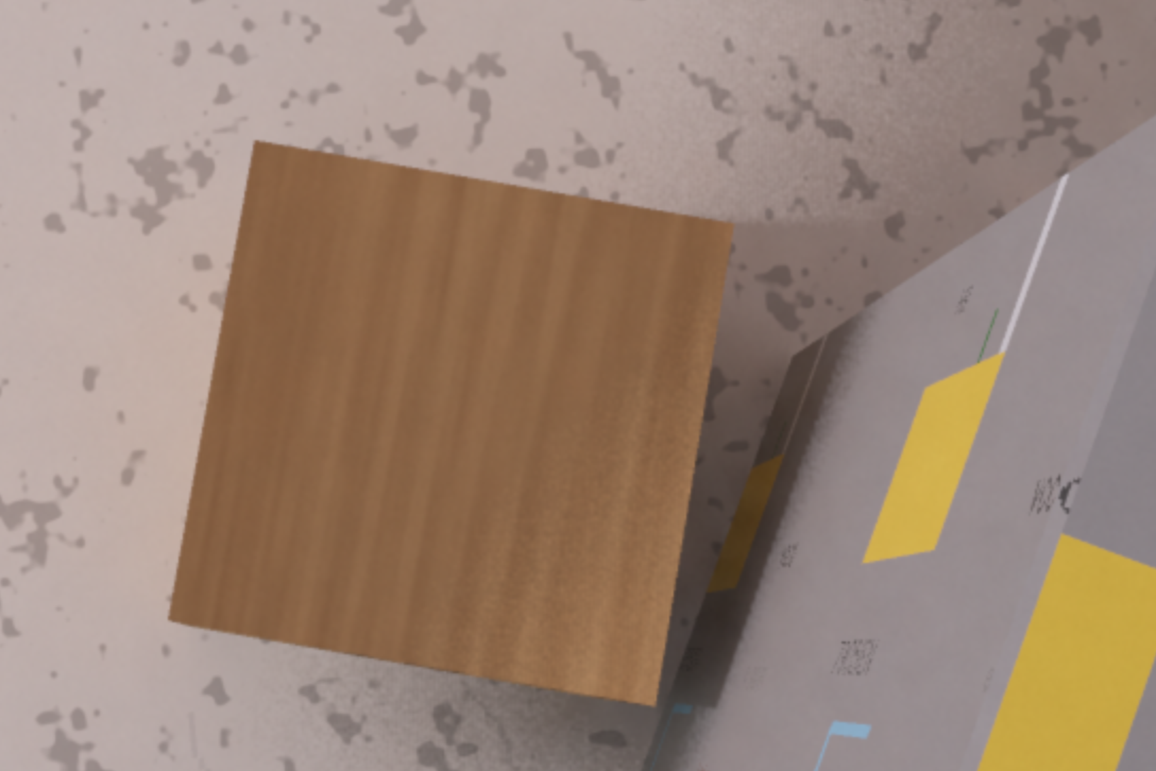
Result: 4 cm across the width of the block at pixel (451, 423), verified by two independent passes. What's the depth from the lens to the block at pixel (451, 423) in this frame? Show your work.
Real size = 4.0 cm (from the question)
Edges: (211, 381), (692, 465)
Size in the image = √((692 − 211)² + (465 − 381)²) = 488 px
Focal length ≈ 2910 px
Depth = focal length × real size ÷ size in the image = 2910 × 4.0 ÷ 488 = 23.9 cm
